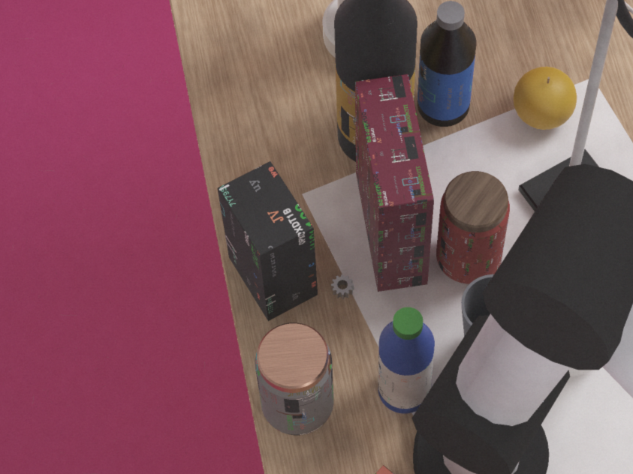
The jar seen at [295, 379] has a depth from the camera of 1.65 metres.
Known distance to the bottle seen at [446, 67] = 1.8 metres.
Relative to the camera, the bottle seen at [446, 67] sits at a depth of 1.8 metres.
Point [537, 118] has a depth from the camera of 1.87 metres.
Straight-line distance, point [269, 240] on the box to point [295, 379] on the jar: 0.15 metres.
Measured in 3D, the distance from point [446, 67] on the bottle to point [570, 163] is 0.17 metres.
